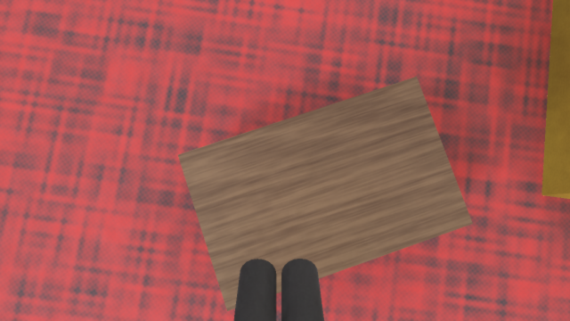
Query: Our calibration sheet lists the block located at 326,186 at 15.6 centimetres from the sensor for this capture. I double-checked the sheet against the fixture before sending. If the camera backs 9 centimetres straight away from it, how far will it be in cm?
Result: 24.6 centimetres
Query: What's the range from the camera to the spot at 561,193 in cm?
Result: 18.9 centimetres
